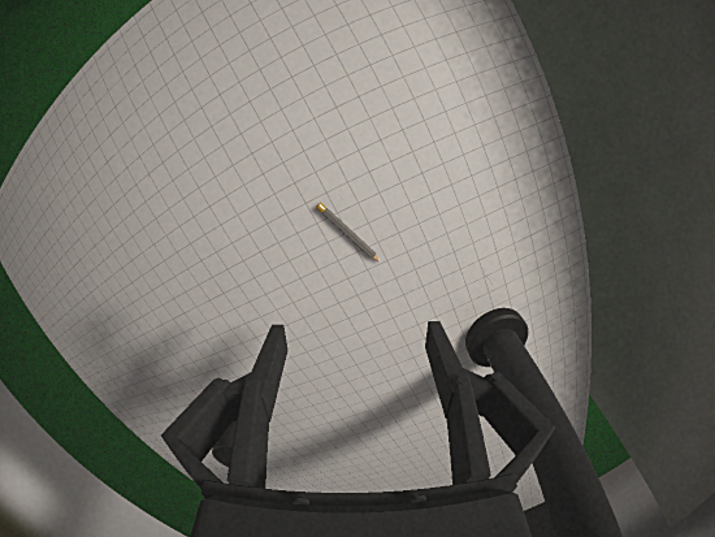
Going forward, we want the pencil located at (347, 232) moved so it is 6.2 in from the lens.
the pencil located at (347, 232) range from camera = 13.4 in.
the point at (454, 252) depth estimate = 14.2 in.
